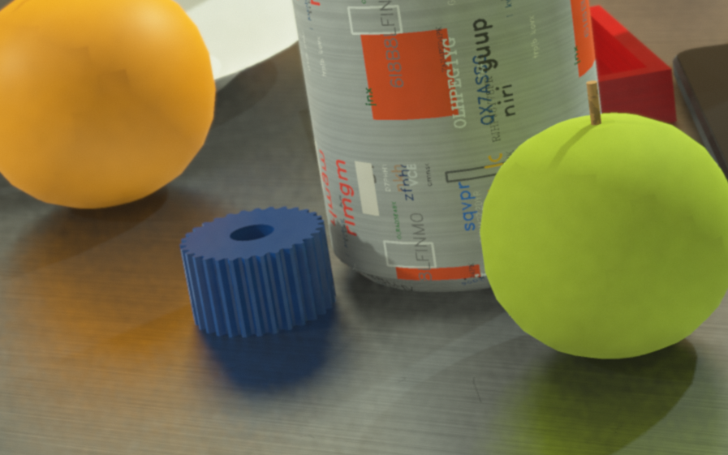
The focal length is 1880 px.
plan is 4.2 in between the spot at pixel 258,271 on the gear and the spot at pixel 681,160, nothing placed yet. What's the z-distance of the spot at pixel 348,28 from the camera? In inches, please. 19 in or so.
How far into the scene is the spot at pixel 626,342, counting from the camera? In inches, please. Around 17 in.
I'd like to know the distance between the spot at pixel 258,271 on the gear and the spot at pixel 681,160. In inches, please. Around 4.8 in, point to point.
